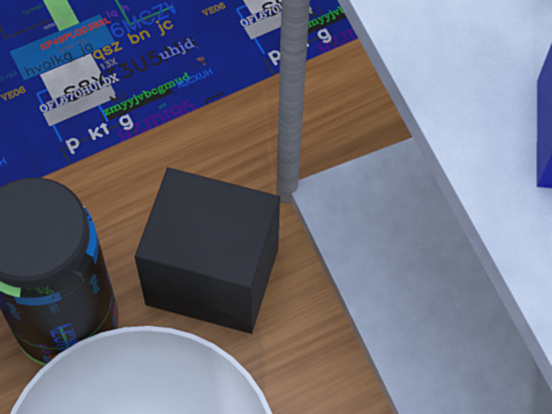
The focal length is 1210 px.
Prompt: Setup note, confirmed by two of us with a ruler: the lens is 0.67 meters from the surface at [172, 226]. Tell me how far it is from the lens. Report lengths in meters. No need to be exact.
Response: It's 0.67 meters.

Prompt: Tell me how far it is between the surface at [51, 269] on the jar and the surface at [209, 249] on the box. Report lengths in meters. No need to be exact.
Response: It comes to 0.1 meters.

